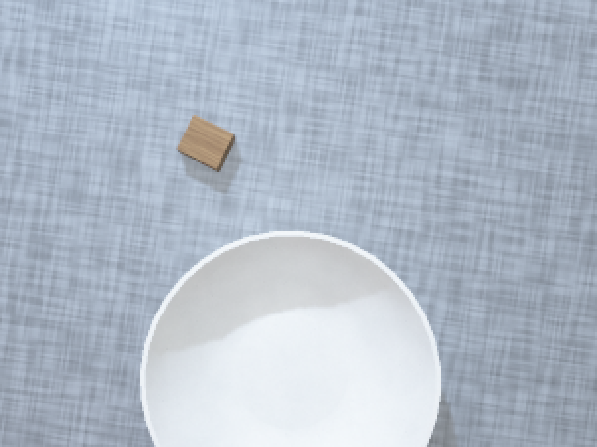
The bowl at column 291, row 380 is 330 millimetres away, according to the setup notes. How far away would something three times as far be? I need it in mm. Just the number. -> 990
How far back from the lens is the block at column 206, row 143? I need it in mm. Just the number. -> 333
